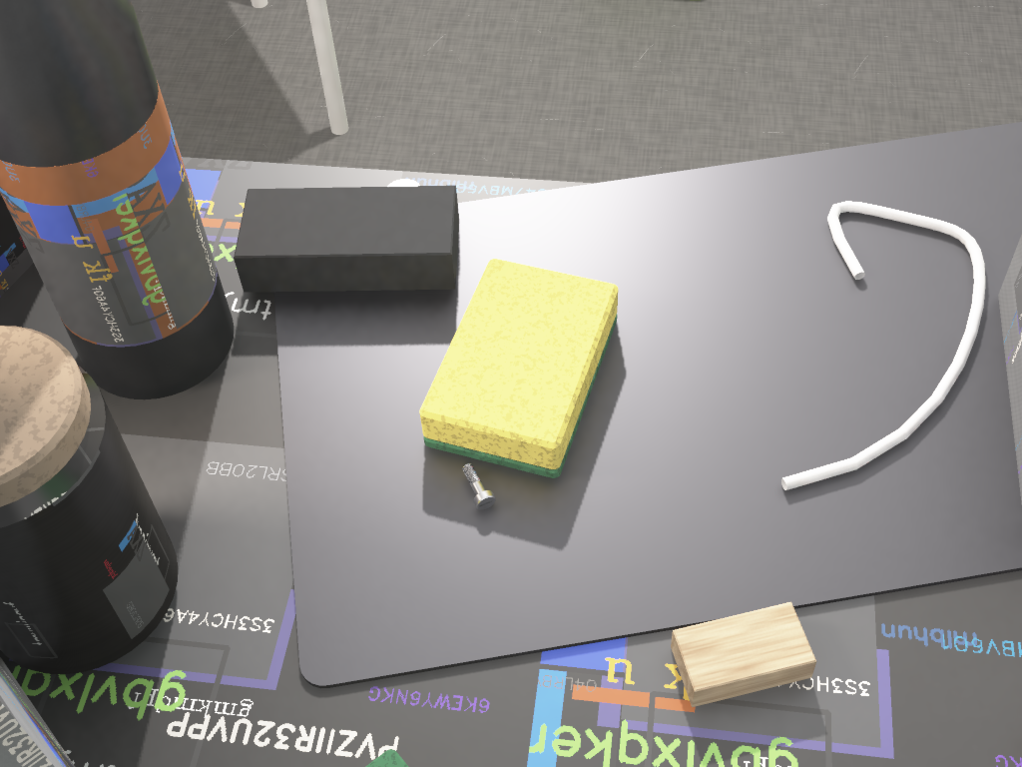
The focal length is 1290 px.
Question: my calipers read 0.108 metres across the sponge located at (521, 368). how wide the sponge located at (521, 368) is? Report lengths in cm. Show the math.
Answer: Physical size ≈ 10.8 cm, as given
Answer: 10.8 cm
